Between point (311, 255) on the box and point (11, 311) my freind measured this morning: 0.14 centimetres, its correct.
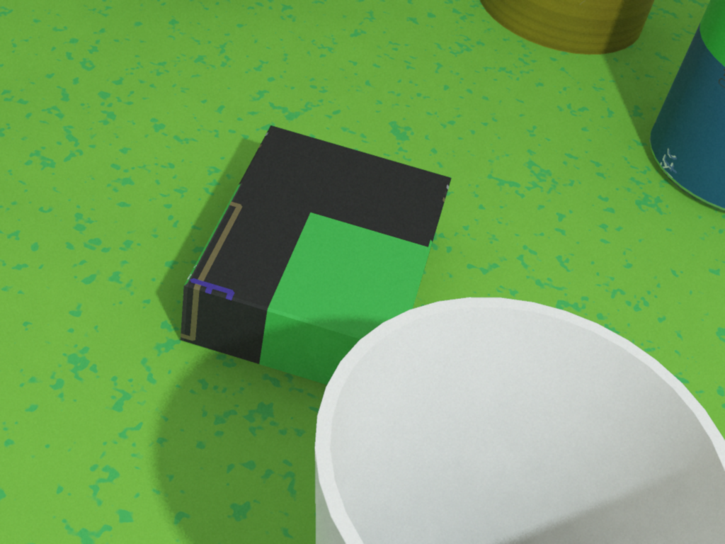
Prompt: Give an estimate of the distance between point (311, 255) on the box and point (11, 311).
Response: About 10 centimetres, going by the photo. Is 0.14 centimetres a typo?

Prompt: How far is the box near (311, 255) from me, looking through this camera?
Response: 34.3 centimetres.

